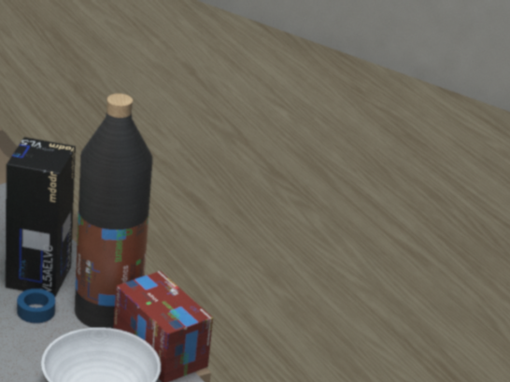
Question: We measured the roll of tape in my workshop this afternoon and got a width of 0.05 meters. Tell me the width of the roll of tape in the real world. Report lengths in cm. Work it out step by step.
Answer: True size = 5.0 cm (as stated)
So the width is 5.0 cm.
